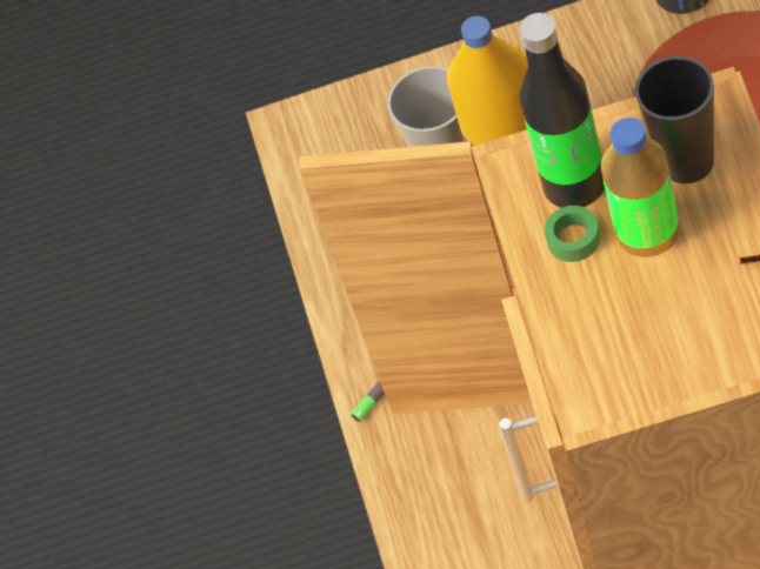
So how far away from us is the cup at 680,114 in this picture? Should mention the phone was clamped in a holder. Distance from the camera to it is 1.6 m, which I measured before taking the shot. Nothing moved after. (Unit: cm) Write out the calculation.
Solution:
Distance = 160.0 cm (as stated)
There's nothing to calculate: the depth is 160.0 cm.
